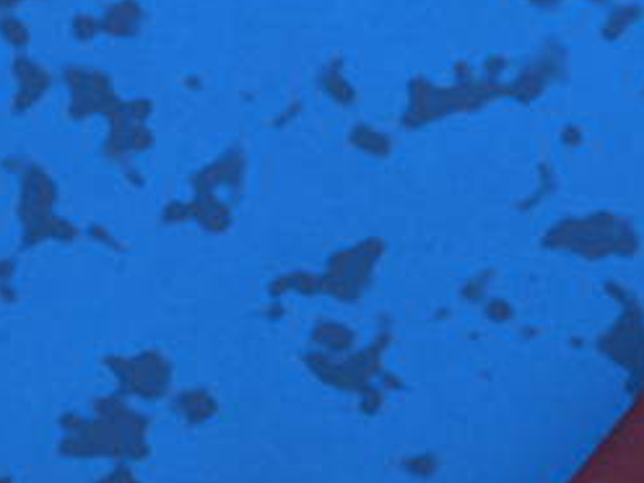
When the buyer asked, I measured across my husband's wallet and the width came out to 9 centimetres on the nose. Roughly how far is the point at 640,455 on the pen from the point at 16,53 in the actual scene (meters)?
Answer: Around 0.09 m
